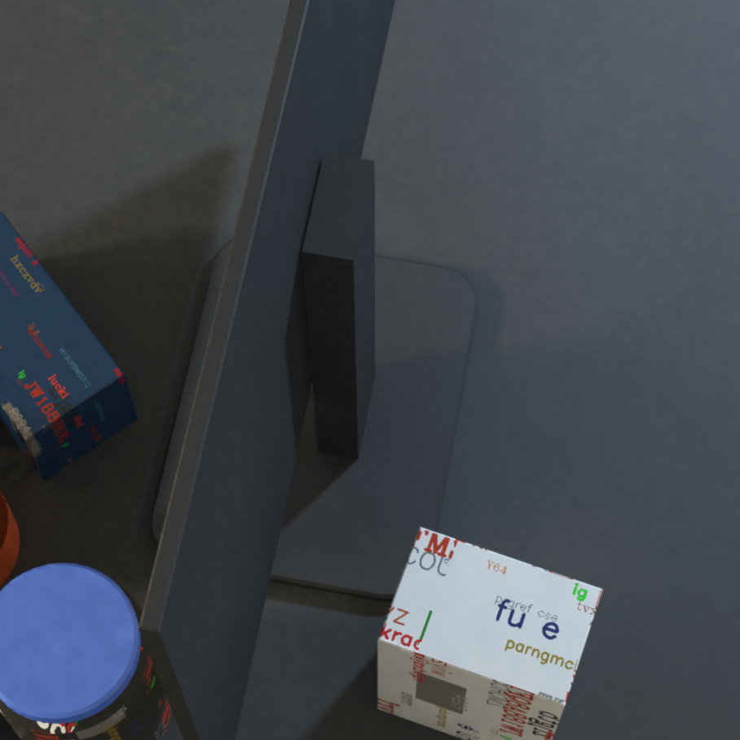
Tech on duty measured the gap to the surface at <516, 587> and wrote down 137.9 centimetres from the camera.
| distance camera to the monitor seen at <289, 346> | 132 centimetres. |
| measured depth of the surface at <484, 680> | 136 centimetres. |
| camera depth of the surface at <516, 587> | 137.9 centimetres. |
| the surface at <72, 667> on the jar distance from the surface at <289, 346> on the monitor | 26.9 centimetres. |
